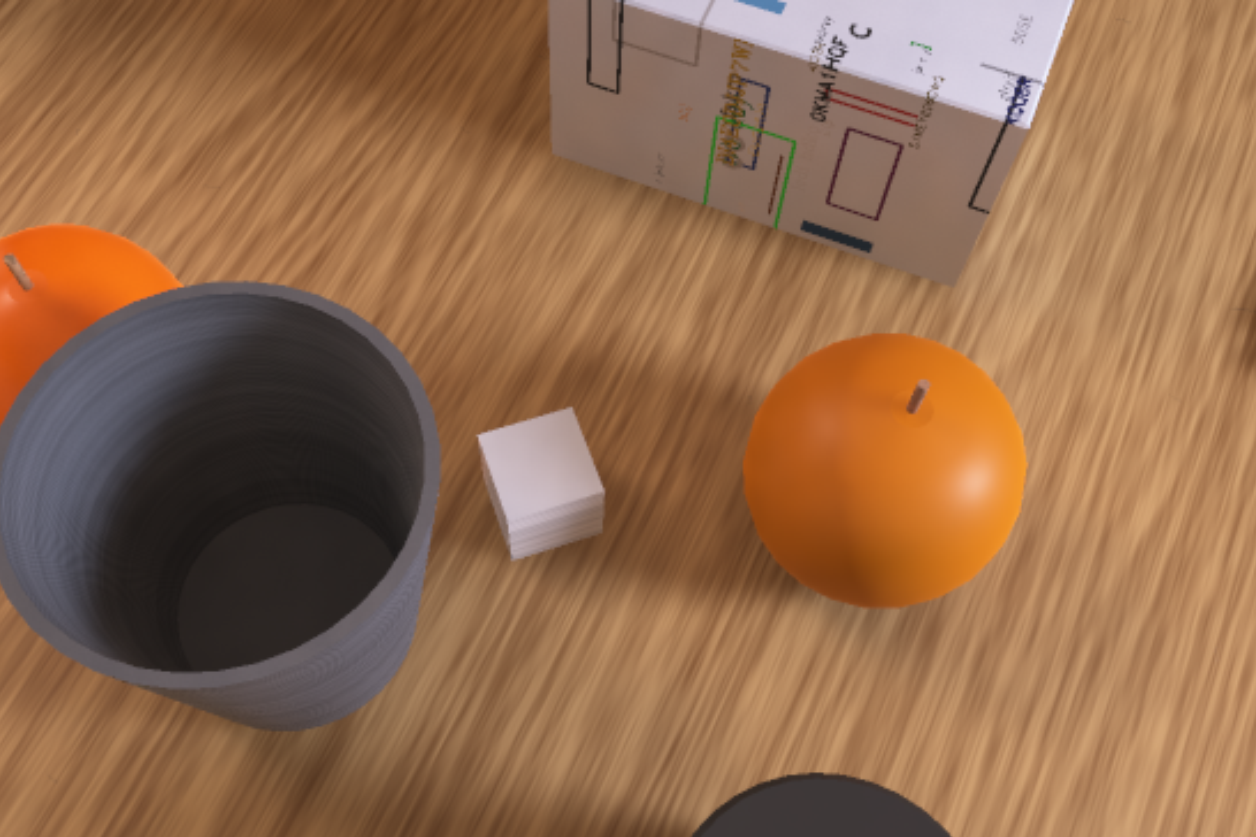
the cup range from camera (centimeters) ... 31.2
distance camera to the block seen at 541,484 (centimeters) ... 30.2
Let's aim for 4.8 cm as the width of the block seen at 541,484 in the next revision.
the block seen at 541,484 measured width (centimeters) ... 2.6
